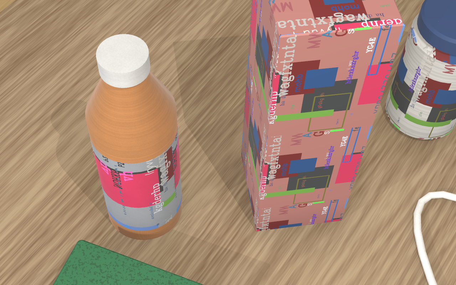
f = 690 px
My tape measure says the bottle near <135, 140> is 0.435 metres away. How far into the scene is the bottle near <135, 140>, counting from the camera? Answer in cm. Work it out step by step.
Depth = 43.5 cm (given)
Answer: 43.5 cm
